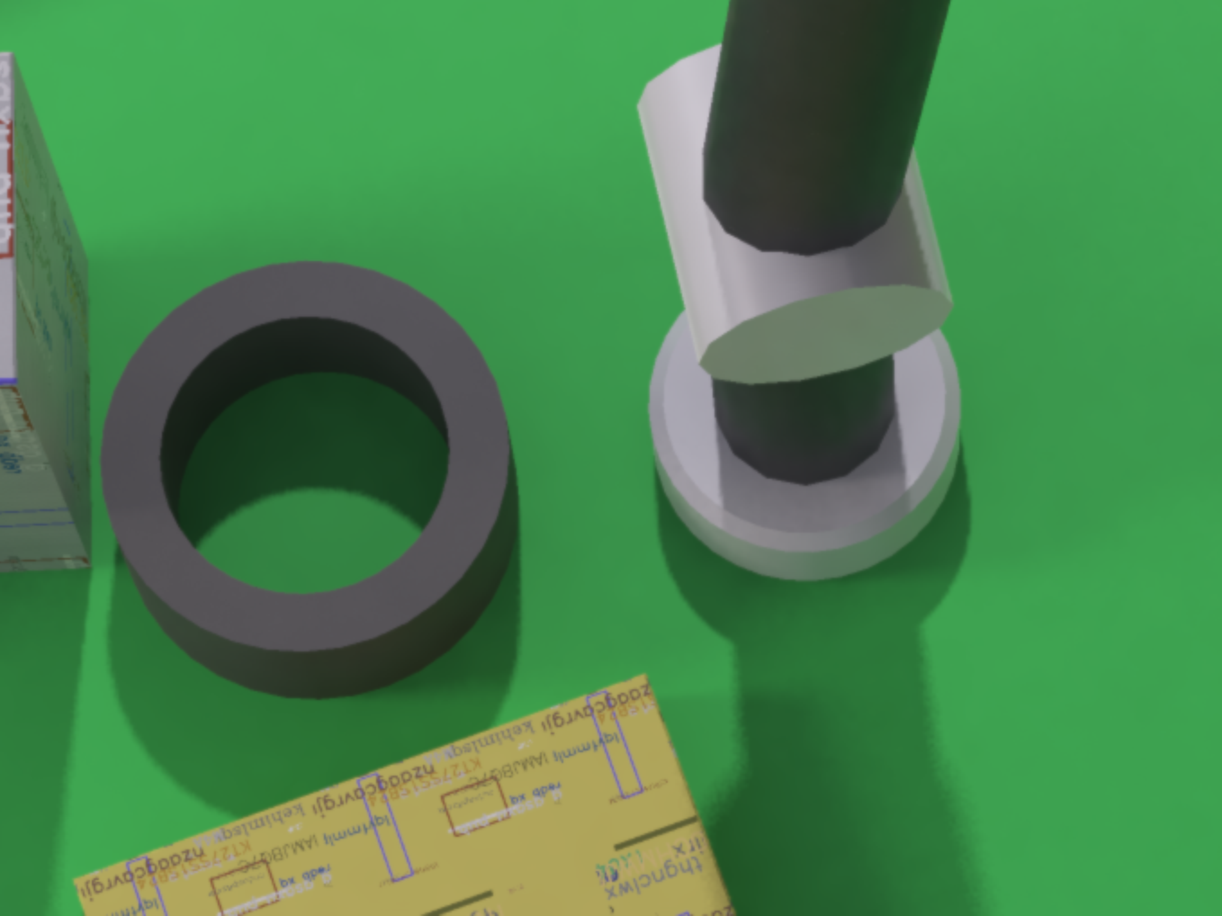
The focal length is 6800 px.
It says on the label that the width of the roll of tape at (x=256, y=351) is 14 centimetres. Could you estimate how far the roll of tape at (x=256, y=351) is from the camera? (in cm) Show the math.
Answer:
Physical size = 14.0 cm (as stated)
Opposite edges: (116, 535), (507, 424)
Size in pixels = sqrt((507 - 116)^2 + (535 - 424)^2) = 406 px
Distance = focal length * physical size / size in pixels = 6800 * 14.0 / 406 = 234.5 cm
